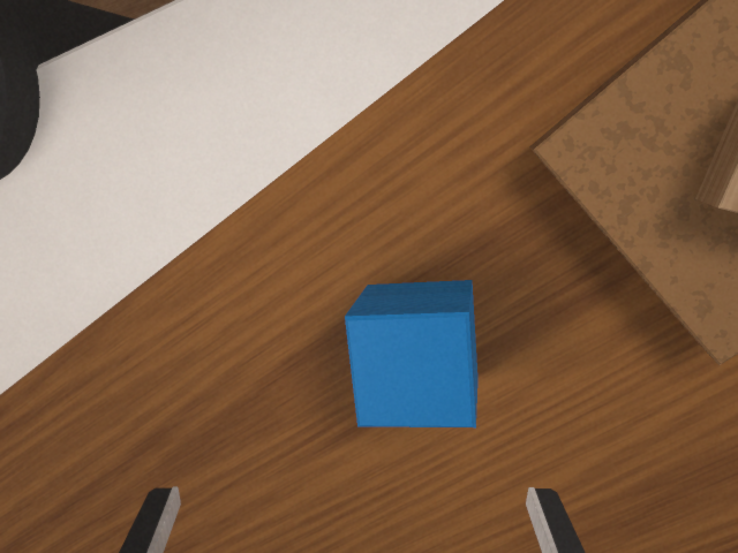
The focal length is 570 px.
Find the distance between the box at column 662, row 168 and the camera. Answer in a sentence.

The camera is 17.8 centimeters from the box at column 662, row 168.

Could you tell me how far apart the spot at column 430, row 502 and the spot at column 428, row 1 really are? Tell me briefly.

About 20 centimeters.

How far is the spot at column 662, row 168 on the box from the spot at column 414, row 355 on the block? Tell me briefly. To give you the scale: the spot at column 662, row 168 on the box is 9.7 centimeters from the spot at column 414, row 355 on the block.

Based on your figure, 9.7 centimeters.

